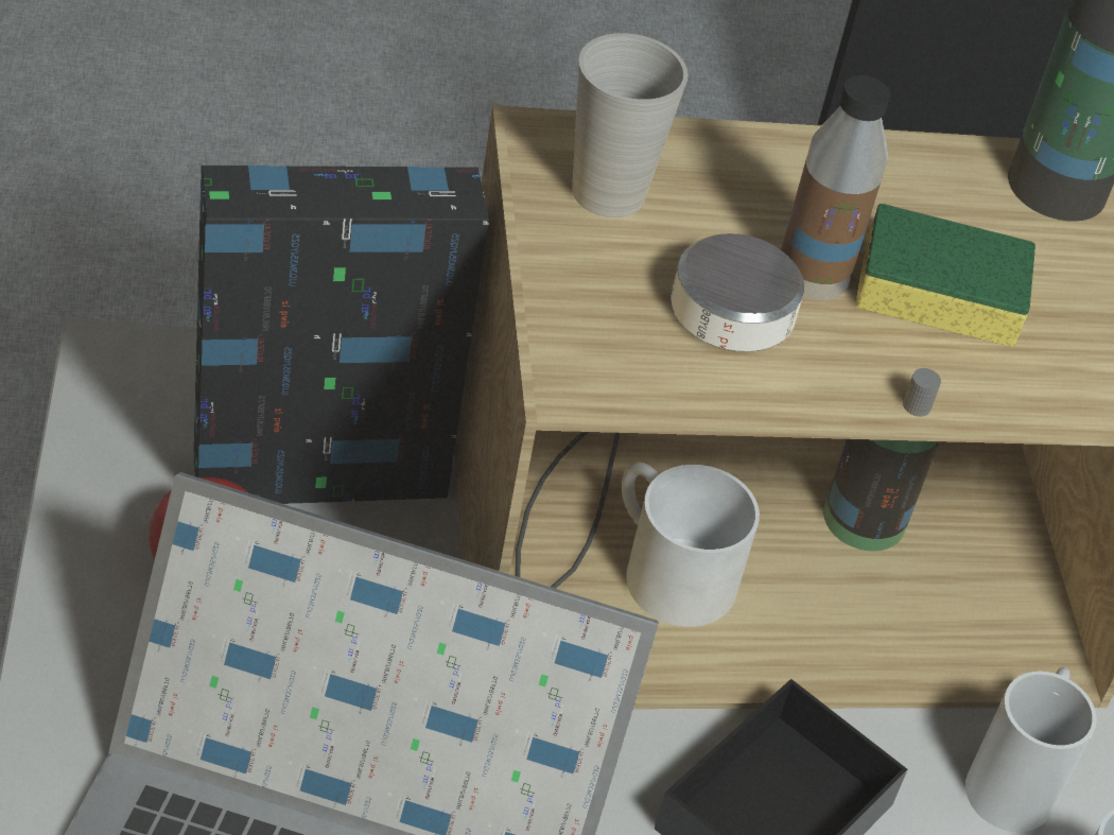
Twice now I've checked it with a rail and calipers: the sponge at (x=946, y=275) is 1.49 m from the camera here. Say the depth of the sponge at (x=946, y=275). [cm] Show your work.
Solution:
Distance = 149.0 cm (as stated)
There's nothing to calculate: the depth is 149.0 cm.
